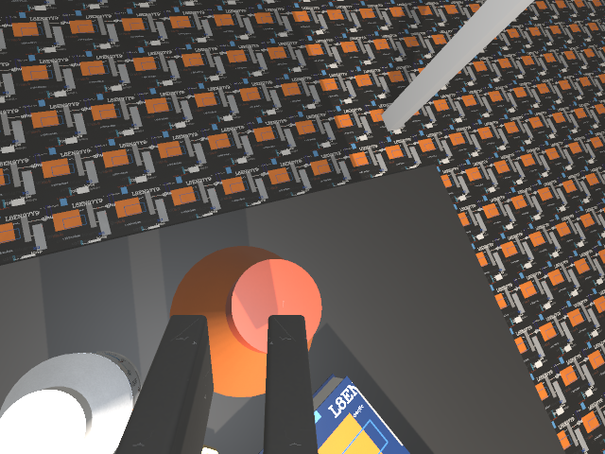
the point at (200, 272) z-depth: 16 centimetres
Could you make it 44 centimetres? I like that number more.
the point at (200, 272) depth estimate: 16 centimetres
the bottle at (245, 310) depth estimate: 11 centimetres
